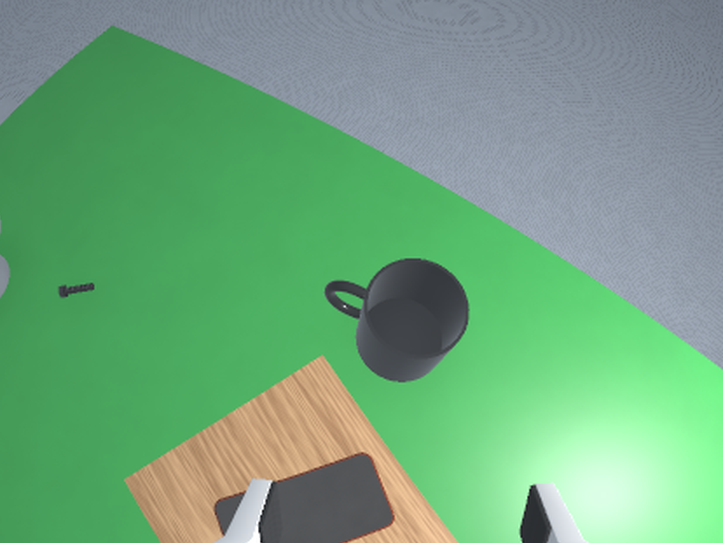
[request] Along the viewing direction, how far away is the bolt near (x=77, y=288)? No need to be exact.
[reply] 46 cm
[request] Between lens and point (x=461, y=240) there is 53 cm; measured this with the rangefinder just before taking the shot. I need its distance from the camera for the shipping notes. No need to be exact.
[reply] 53 cm
